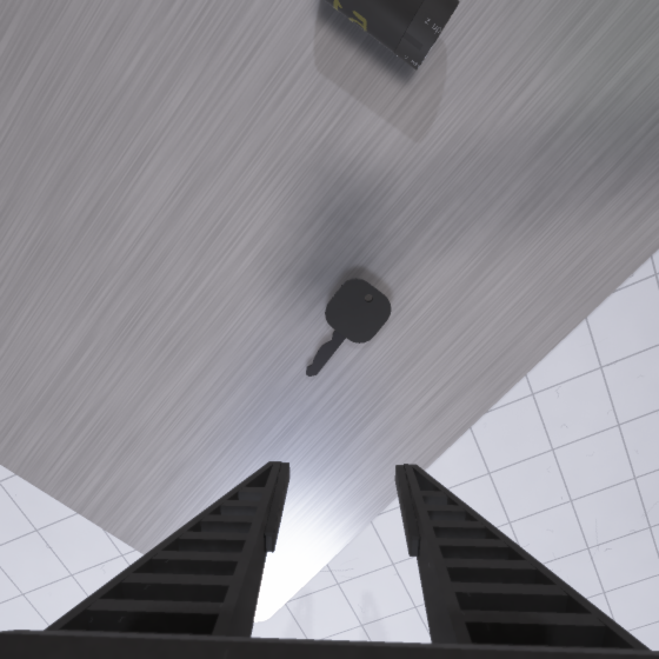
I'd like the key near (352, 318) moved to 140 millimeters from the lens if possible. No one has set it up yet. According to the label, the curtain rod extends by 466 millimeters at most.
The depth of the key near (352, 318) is 213 millimeters.
